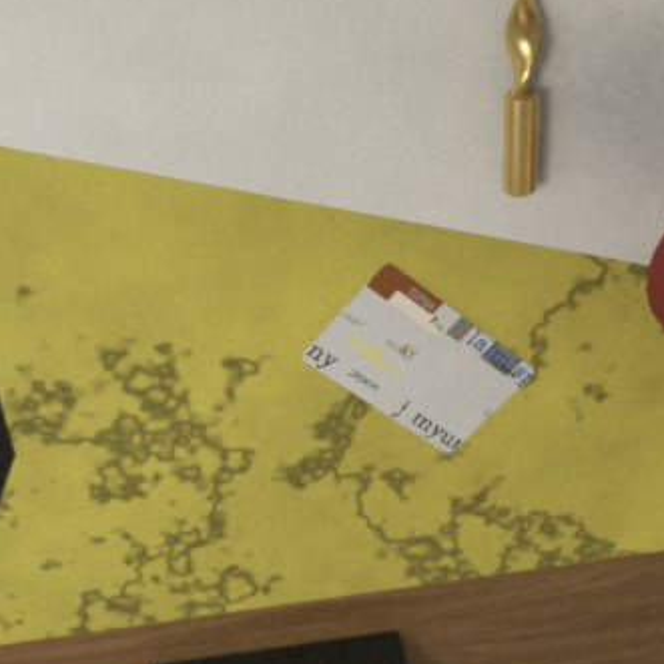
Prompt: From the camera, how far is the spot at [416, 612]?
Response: That's 174.9 cm.

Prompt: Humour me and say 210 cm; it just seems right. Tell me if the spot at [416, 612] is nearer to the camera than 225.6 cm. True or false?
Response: true

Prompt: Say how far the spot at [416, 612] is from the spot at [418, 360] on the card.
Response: About 150.1 cm.

